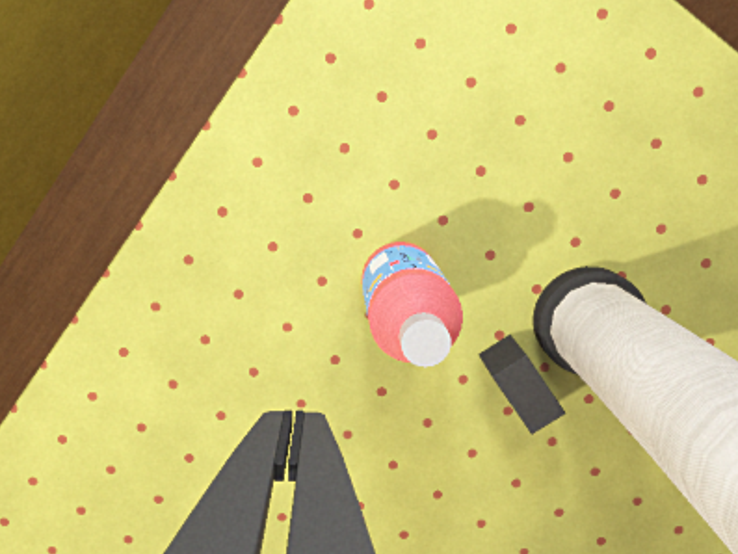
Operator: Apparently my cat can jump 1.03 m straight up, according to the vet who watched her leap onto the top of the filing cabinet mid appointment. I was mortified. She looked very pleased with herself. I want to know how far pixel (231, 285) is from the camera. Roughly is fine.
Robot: 0.5 m
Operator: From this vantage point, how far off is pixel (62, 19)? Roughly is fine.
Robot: 0.79 m
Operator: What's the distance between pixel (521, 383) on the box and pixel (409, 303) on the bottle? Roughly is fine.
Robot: 0.15 m
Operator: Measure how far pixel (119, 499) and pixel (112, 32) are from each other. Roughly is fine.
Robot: 0.79 m
